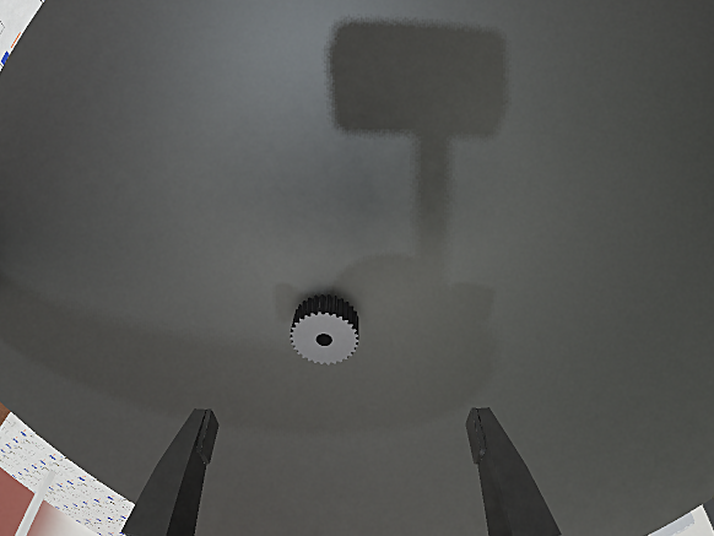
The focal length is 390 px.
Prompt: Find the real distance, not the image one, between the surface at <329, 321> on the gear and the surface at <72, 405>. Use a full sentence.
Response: Taking depth into account, the surface at <329, 321> on the gear and the surface at <72, 405> are 25 cm apart.

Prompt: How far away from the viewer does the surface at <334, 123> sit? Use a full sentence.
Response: The camera sees the surface at <334, 123> at a depth of 15.1 cm.

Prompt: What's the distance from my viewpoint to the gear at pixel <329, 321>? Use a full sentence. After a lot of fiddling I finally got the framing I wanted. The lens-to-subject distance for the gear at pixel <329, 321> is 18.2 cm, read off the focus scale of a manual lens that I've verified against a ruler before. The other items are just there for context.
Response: The gear at pixel <329, 321> is at a depth of 18.2 cm.

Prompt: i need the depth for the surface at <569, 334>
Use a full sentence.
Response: The surface at <569, 334> has a depth from the camera of 20.5 cm.

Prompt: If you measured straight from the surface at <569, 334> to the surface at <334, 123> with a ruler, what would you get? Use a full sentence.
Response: The straight-line distance between the surface at <569, 334> and the surface at <334, 123> is 17.4 cm.

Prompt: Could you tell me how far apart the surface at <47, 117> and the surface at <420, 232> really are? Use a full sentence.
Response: In the real scene, the surface at <47, 117> and the surface at <420, 232> are separated by 19.3 cm, point to point.

